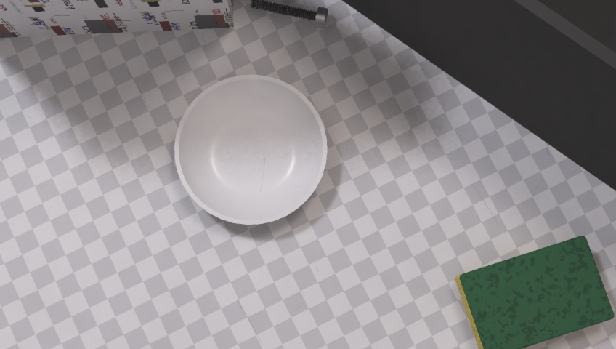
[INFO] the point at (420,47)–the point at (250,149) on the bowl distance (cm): 14.2
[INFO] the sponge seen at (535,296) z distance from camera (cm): 61
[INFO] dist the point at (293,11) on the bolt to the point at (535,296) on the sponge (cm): 26.2
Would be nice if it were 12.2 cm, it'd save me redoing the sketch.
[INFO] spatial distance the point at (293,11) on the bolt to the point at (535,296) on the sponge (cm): 26.2
